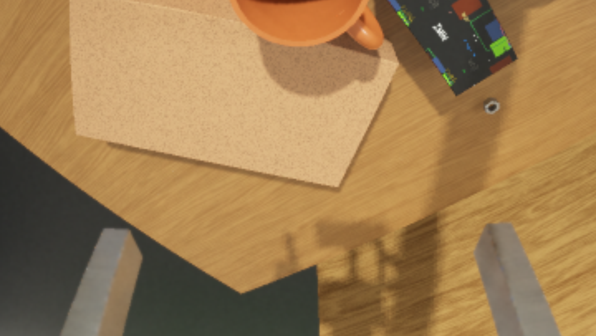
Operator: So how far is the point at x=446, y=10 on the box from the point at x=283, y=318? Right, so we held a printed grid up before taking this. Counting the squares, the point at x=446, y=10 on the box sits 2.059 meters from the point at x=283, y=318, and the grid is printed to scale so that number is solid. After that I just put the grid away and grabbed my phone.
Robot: 2.059 meters.
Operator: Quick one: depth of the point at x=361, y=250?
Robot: 0.761 meters.
